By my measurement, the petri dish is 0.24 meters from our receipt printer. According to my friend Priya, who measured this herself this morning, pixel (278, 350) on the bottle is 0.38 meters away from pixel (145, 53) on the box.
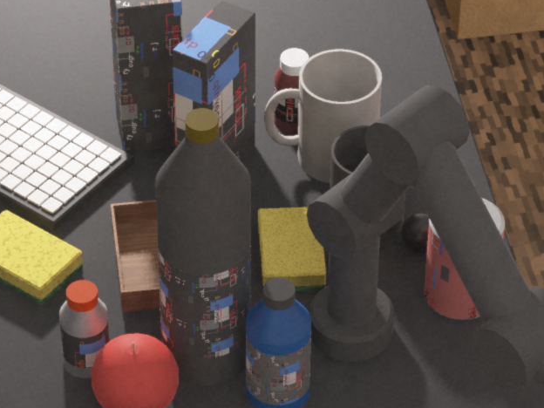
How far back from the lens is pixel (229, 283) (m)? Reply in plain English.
2.11 meters from the camera.
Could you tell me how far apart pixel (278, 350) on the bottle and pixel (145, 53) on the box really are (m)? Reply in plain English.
It comes to 0.38 meters.
